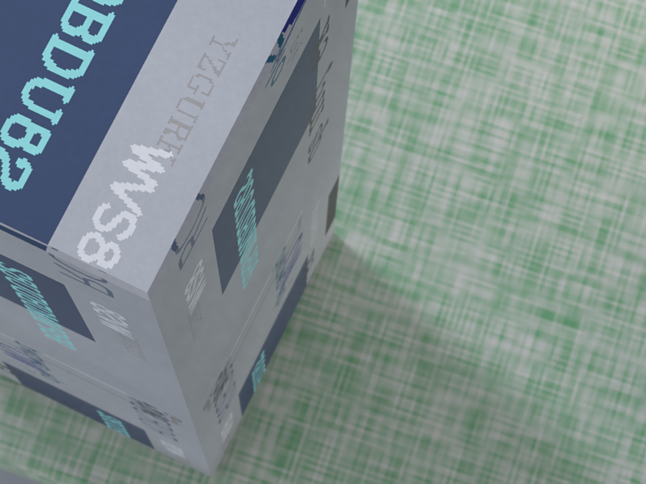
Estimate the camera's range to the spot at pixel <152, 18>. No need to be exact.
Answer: 26 centimeters
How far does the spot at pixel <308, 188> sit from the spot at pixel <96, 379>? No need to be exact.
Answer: 6 centimeters
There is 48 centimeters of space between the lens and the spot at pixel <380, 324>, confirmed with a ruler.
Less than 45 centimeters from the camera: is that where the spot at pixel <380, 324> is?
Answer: no
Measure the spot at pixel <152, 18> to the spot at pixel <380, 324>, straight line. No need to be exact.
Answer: 23 centimeters
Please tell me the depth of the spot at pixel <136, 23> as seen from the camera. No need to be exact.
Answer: 26 centimeters
